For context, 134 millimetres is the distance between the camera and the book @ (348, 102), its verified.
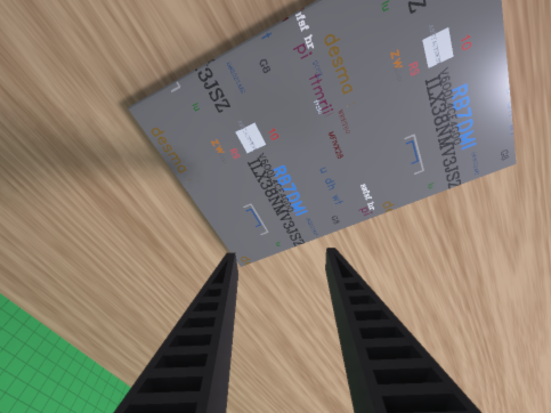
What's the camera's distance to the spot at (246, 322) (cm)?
approx. 22.4 cm
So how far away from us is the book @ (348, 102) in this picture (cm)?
13.4 cm
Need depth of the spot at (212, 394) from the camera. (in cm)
approx. 6.1 cm
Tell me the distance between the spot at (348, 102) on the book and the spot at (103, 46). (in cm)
approx. 11.2 cm
